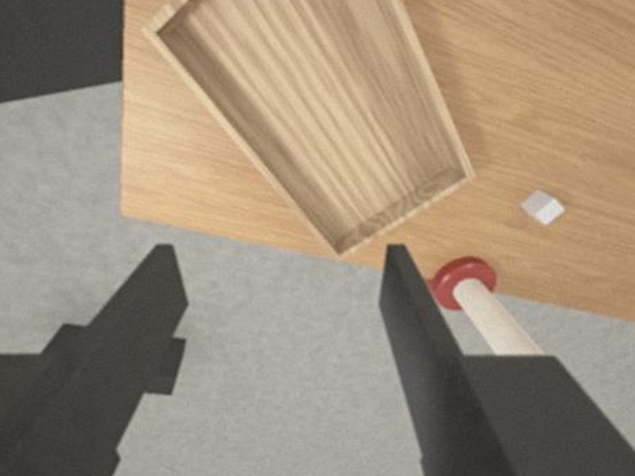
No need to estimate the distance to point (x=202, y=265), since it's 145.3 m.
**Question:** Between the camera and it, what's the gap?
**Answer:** Roughly 145.3 cm. The 145.3 m figure must have the wrong number or unit.

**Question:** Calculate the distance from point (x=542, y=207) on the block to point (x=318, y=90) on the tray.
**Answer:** 30.6 cm.

